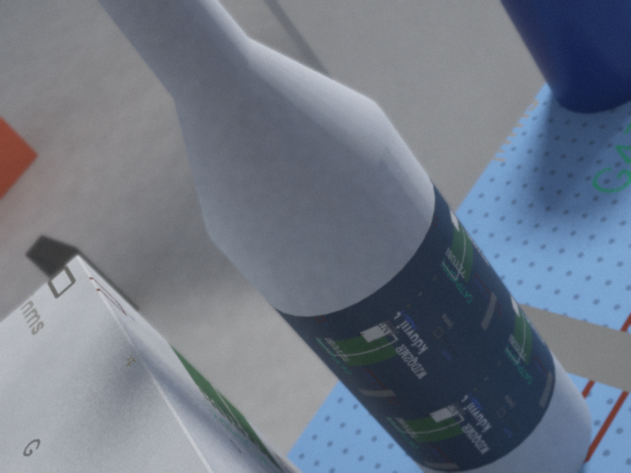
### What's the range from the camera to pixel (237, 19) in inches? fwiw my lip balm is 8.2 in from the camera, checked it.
Roughly 119.6 in from the viewpoint.

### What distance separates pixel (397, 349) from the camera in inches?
About 17 in from the camera.

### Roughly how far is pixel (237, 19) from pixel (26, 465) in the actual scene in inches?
Roughly 108.7 in.

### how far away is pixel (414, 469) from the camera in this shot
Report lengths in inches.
I'd estimate 21.7 in.

